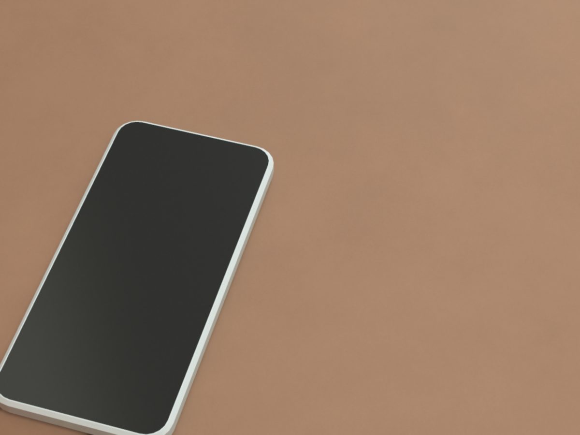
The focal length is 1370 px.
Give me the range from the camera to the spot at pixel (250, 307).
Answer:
0.55 m
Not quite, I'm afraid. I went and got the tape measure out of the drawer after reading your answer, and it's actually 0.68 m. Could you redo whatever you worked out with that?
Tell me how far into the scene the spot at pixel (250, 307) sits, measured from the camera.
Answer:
0.68 m
